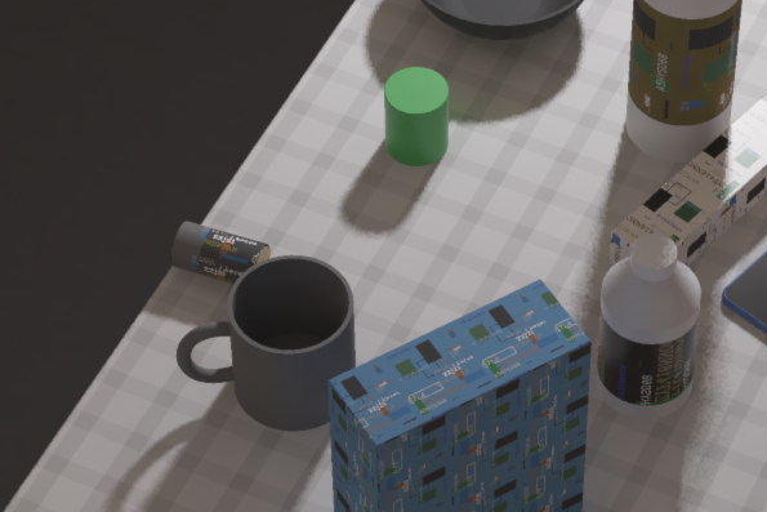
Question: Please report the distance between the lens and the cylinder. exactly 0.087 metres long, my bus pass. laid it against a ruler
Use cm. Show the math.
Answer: True size ≈ 7.1 cm
Opposite edges: (416, 67), (416, 165)
Size in pixels = 165 - 67 = 98 px
Focal length ≈ 3150 px
Distance = focal length × true size / size in pixels = 3150 × 7.1 / 98 = 228.2 cm
